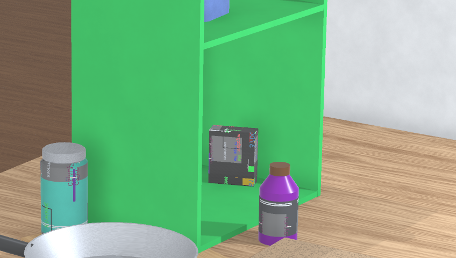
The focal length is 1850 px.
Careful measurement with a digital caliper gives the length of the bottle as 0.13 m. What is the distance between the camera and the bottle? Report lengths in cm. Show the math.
Actual size ~ 13.0 cm (given)
Opposite edges: (277, 241), (279, 161)
Size in pixels = sqrt((279 - 277)**2 + (241 - 161)**2) = 80 px
Distance = focal length * actual size / size in pixels = 1850 * 13.0 / 80 = 300.6 cm
